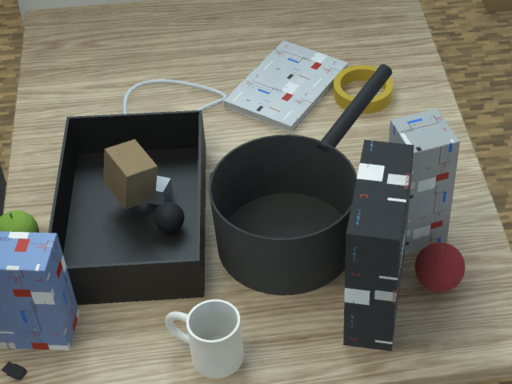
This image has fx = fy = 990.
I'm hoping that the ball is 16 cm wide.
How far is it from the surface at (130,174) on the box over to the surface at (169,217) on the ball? 8 cm.
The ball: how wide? 4 cm.
